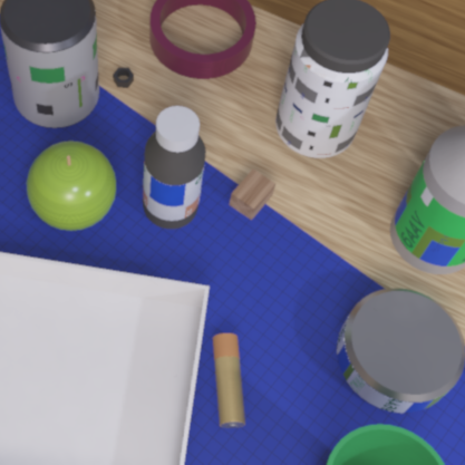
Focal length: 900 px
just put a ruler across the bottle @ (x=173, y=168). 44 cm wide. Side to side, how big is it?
That 44 cm doesn't fit this picture. I'd estimate 44 mm.
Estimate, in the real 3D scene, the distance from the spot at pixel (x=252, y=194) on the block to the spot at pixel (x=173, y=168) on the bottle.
98 mm
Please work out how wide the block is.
24 mm
